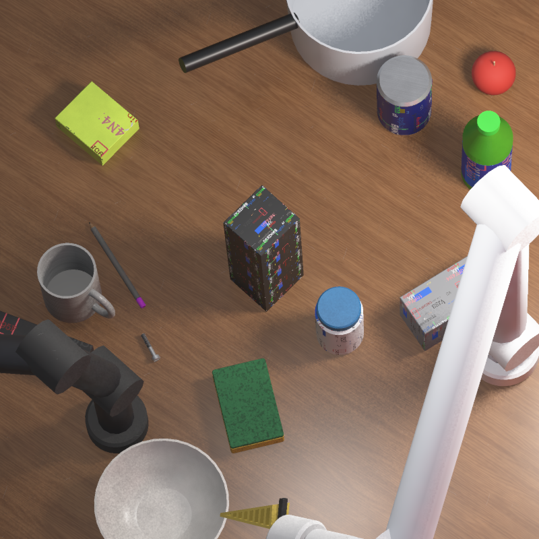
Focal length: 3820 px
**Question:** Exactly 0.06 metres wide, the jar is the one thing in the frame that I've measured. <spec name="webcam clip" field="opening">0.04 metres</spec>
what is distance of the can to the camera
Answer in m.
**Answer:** ~4.88 metres.

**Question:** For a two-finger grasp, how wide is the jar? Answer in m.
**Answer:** 0.06 metres.

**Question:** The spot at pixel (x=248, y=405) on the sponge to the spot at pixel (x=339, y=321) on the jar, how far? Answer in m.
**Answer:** ~0.16 metres.

